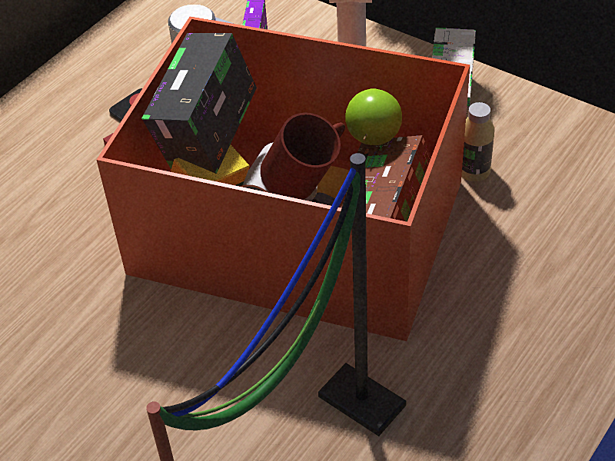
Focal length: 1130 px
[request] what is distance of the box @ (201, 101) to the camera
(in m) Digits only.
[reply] 1.4
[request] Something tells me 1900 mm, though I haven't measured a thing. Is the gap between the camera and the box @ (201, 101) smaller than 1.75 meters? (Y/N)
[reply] Y
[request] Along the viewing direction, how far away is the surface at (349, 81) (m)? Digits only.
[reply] 1.57
